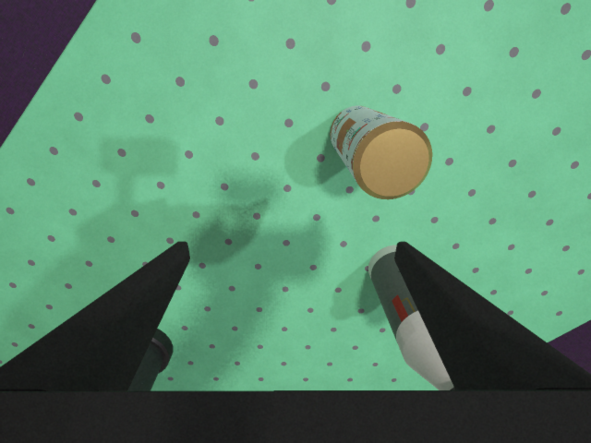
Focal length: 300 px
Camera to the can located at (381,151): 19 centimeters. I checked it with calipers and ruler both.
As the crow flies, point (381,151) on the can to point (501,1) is 21.3 centimeters.
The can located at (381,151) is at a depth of 19 centimeters.
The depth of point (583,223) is 36.3 centimeters.
